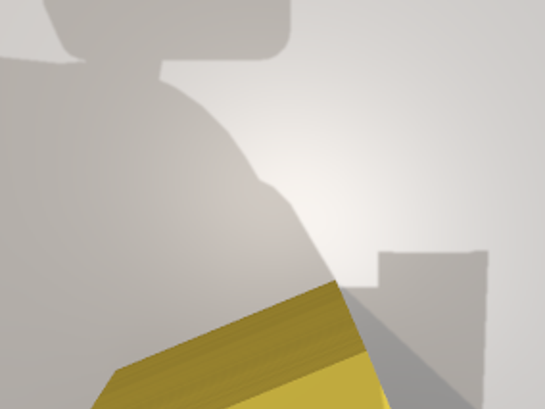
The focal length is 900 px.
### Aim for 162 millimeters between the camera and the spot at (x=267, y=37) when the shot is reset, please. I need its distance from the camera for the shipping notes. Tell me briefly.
The spot at (x=267, y=37) is at a depth of 193 millimeters.

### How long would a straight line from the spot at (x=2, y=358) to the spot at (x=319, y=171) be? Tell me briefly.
Measured point to point, the spot at (x=2, y=358) and the spot at (x=319, y=171) are 81 millimeters apart.

